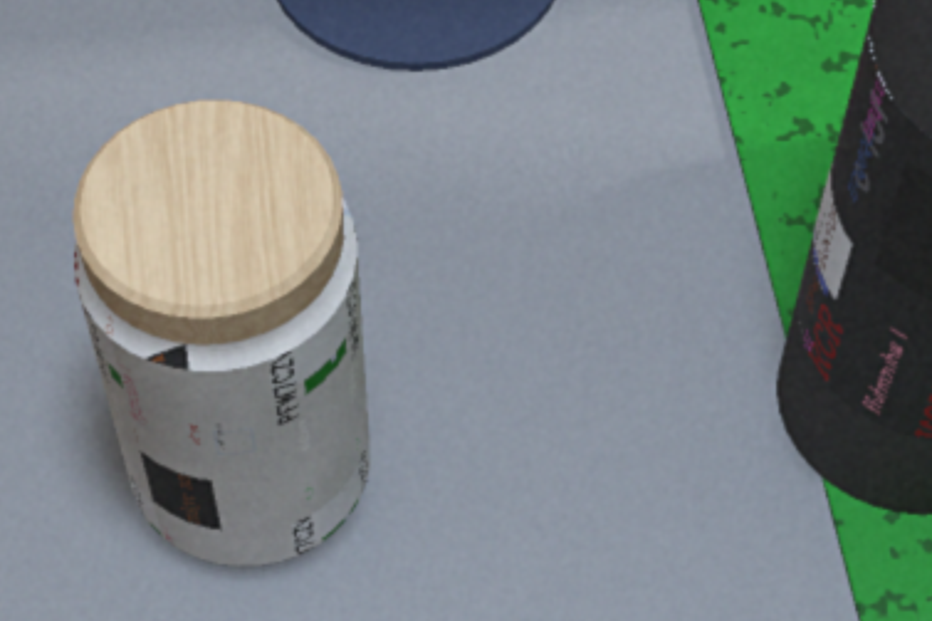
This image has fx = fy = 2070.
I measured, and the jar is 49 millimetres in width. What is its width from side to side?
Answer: 49 millimetres.
